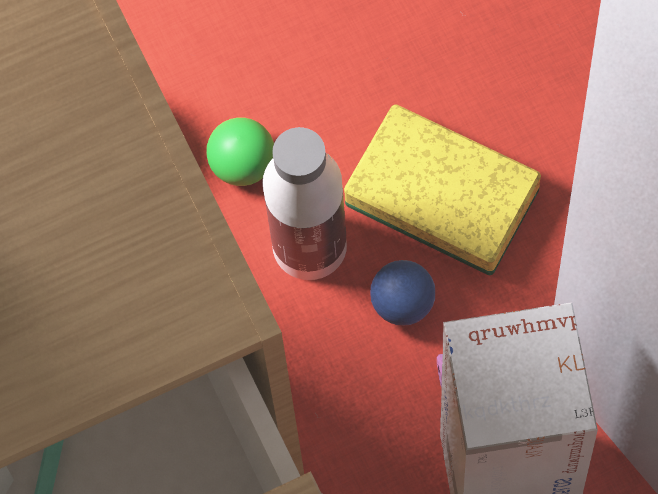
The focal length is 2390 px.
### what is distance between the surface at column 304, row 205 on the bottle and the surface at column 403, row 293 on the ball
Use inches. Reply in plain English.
Measured point to point, the surface at column 304, row 205 on the bottle and the surface at column 403, row 293 on the ball are 3.8 inches apart.

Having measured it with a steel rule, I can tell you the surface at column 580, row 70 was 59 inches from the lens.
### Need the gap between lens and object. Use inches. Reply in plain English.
The surface at column 580, row 70 is at a depth of 59 inches.

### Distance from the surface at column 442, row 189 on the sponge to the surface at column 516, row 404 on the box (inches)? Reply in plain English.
The surface at column 516, row 404 on the box and the surface at column 442, row 189 on the sponge are 10.4 inches apart.

